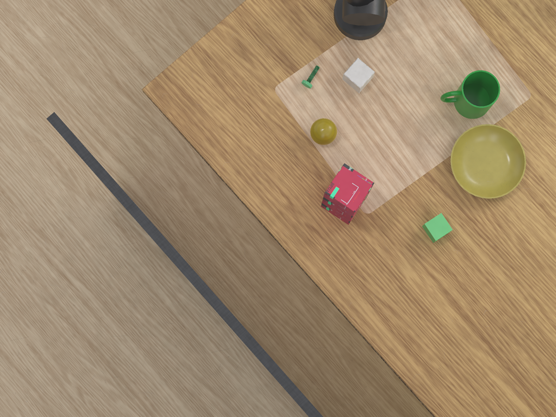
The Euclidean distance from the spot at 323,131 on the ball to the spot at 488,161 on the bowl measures 1.2 feet.
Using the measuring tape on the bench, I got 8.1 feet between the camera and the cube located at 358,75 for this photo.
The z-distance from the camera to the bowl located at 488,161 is 8.2 feet.
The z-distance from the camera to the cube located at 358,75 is 8.1 feet.
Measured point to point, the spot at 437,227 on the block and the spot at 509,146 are 0.8 feet apart.
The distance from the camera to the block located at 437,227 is 8 feet.
